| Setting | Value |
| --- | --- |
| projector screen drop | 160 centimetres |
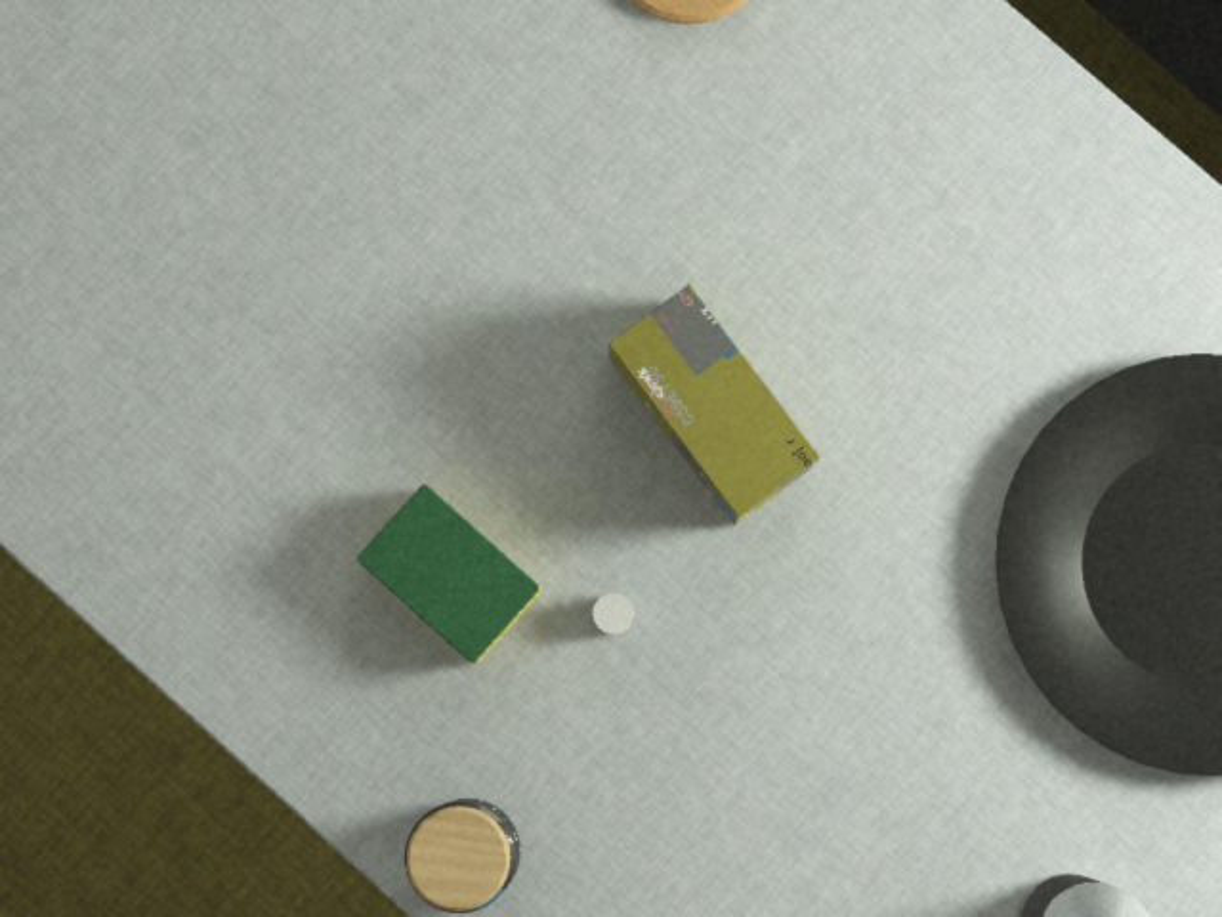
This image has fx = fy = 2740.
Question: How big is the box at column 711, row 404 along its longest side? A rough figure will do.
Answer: approx. 13 centimetres

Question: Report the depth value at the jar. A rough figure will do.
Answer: approx. 160 centimetres

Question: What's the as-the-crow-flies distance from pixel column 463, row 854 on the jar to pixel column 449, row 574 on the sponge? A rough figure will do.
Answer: approx. 18 centimetres

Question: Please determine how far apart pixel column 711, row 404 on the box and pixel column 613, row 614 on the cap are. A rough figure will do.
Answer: approx. 15 centimetres

